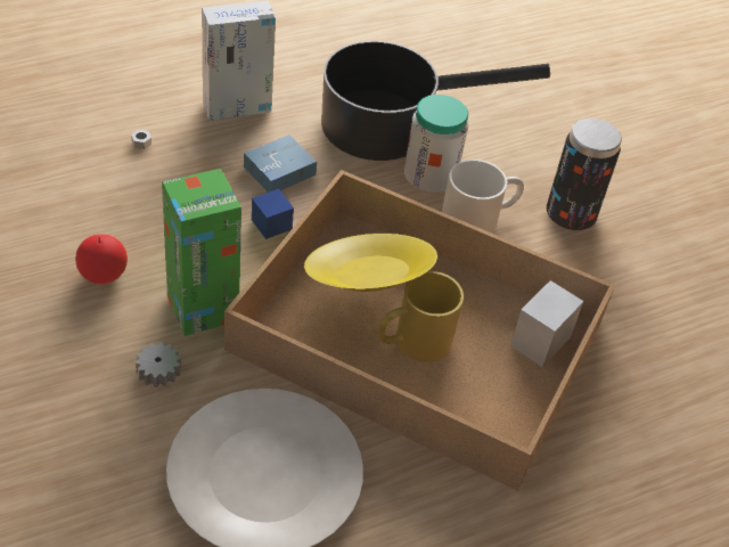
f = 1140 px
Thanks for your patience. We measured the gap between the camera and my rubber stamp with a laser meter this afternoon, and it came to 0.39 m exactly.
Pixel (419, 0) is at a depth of 1.99 m.
